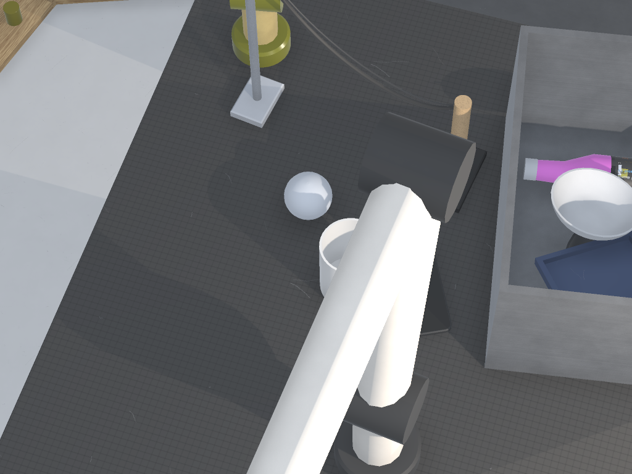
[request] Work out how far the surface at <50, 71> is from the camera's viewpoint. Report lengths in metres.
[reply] Approximately 3.44 m.
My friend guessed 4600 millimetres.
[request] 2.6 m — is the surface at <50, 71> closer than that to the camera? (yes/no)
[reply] No
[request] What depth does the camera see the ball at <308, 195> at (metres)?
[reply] Roughly 2.2 m from the viewpoint.
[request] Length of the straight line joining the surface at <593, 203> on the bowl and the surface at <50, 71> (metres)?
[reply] That's roughly 1.59 m.
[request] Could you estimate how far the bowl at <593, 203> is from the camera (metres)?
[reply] 2.2 m, roughly.
